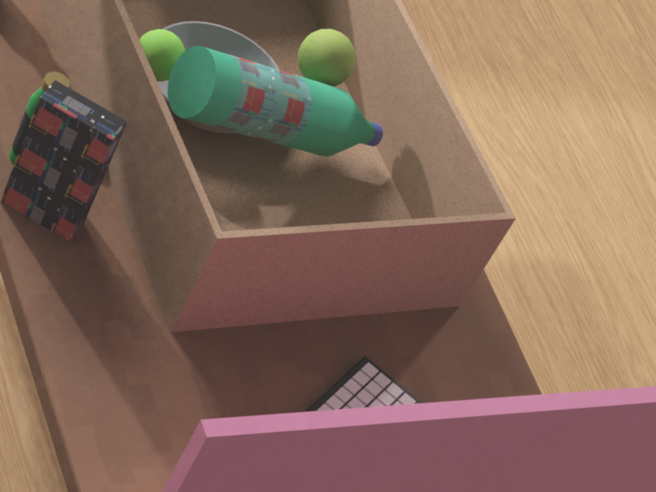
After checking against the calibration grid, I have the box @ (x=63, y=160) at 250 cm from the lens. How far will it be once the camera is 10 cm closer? 240 cm
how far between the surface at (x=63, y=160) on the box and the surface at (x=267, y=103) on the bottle About 28 cm
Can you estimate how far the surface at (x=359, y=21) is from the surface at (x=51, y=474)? About 84 cm
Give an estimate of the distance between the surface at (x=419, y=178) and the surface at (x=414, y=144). About 4 cm
